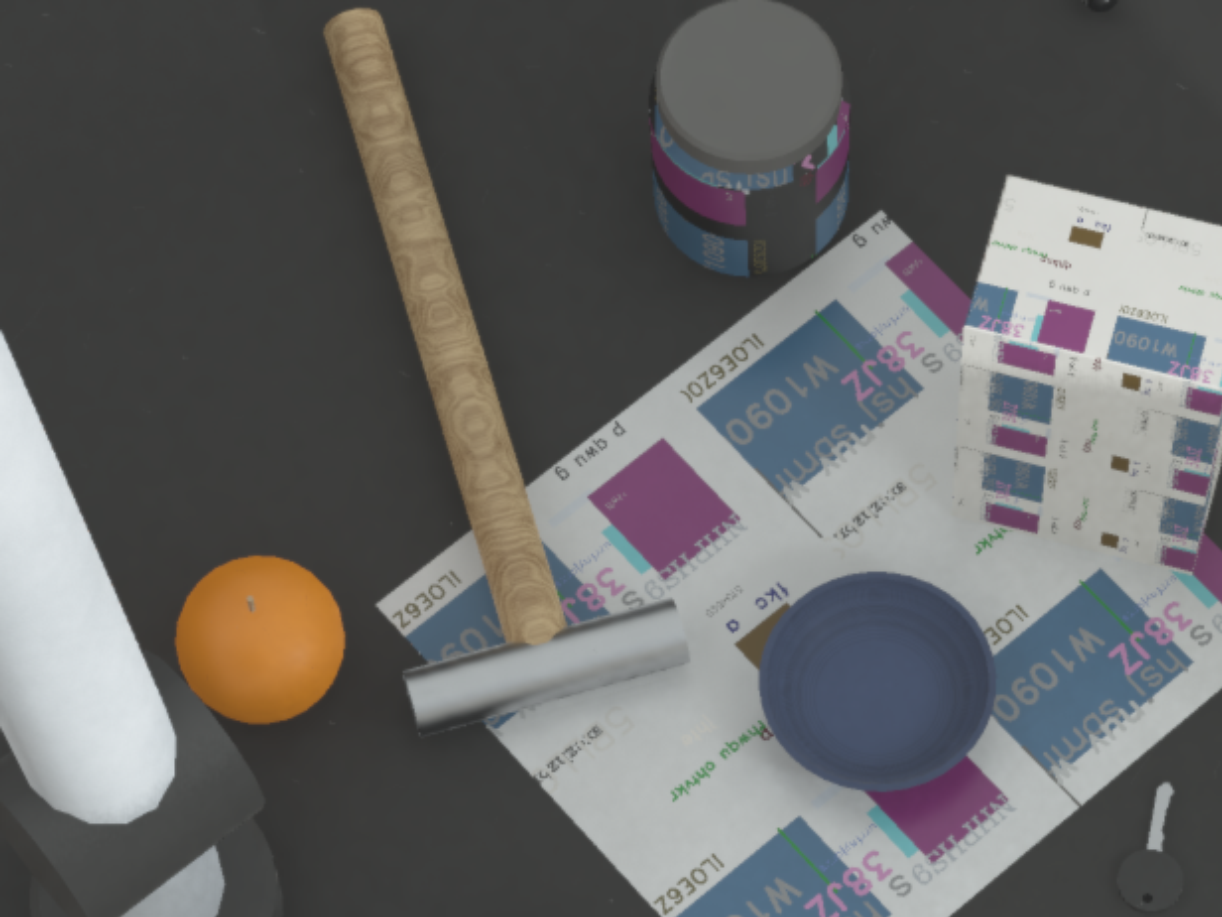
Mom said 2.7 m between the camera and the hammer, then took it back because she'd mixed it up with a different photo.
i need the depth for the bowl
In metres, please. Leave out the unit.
2
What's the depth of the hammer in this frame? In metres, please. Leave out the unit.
2
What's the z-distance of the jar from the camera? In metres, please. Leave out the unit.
2
